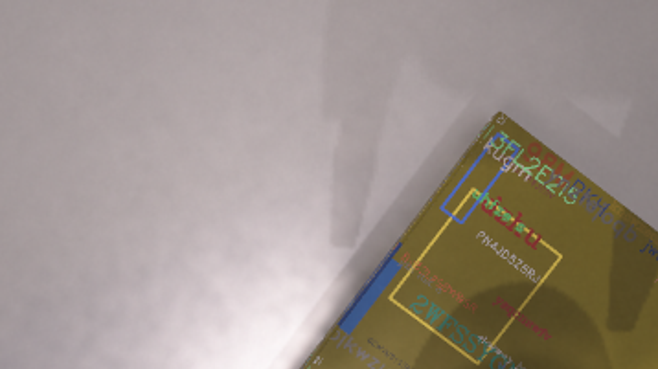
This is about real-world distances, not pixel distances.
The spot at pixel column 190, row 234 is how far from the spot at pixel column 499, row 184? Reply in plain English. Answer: It's about 9.5 cm.
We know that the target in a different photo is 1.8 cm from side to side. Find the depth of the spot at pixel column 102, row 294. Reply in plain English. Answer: It's 18.2 cm away.
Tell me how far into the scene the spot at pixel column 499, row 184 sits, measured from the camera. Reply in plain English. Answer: Estimated at 14.1 cm.
